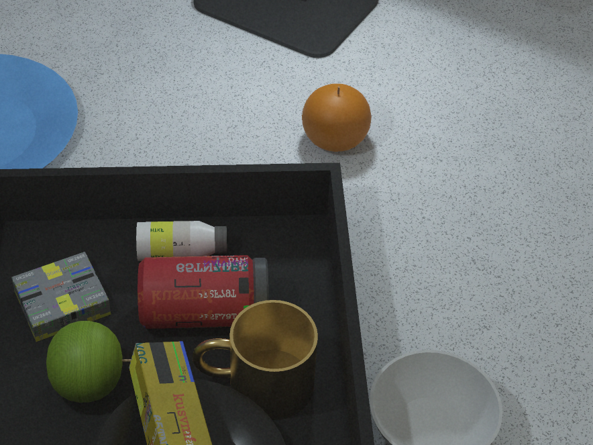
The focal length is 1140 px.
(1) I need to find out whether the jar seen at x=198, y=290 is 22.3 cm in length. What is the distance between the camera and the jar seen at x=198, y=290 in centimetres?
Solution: 113.7
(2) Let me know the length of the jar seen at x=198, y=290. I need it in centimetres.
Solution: 13
